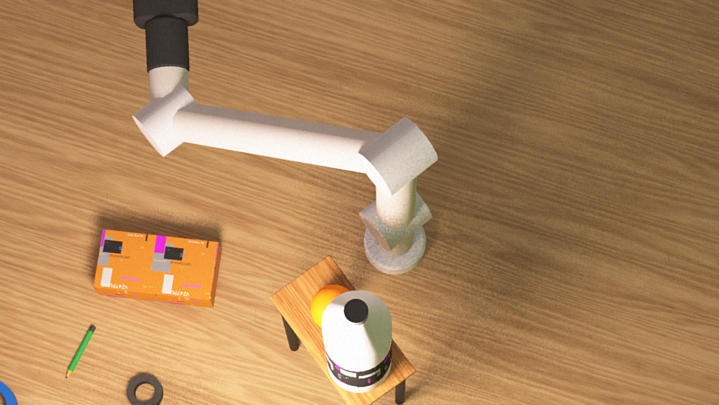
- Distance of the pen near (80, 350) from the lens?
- 2.69 metres
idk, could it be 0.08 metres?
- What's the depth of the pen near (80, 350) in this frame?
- 2.69 metres
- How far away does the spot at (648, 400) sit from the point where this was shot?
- 2.66 metres
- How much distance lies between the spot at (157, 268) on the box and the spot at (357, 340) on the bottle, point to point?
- 0.63 metres
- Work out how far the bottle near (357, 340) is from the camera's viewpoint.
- 2.13 metres
